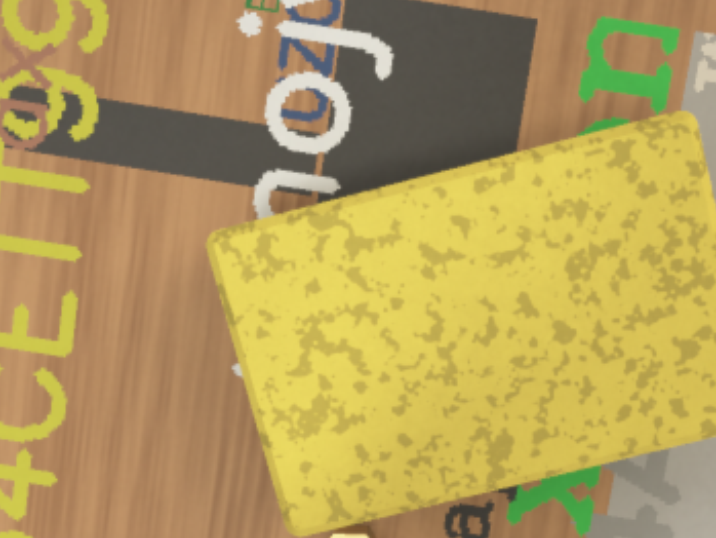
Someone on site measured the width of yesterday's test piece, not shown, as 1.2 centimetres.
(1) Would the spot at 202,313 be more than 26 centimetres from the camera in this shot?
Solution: No
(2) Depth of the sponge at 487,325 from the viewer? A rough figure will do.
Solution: Approximately 18 centimetres
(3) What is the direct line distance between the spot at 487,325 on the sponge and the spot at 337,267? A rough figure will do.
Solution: Approximately 3 centimetres
